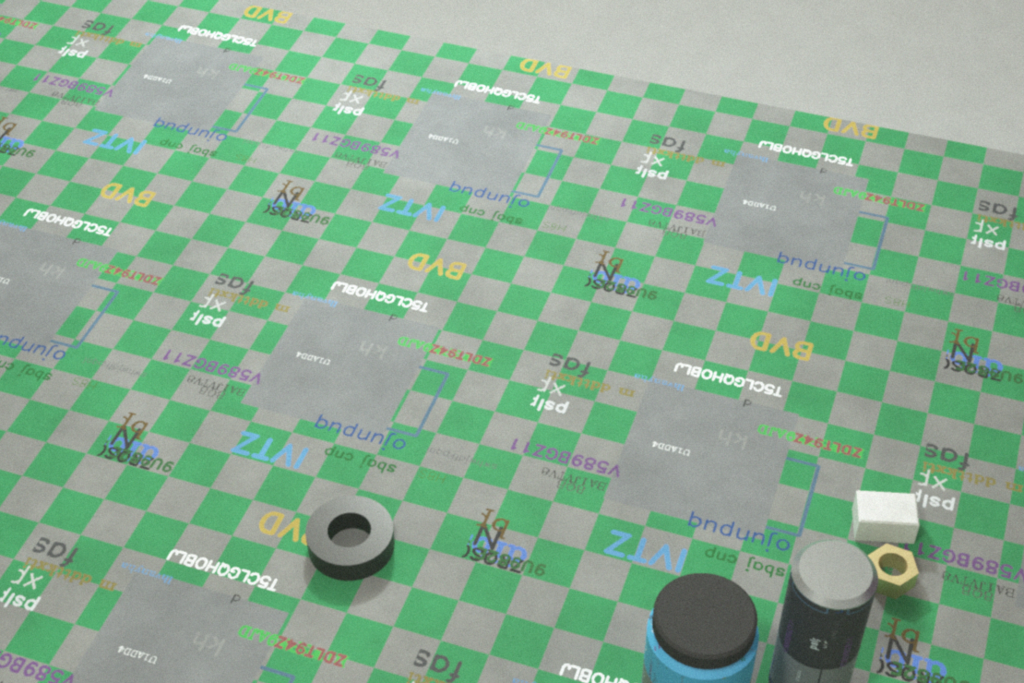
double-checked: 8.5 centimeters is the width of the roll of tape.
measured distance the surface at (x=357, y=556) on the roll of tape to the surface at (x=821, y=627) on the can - 45.7 centimeters
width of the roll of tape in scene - 8.5 centimeters
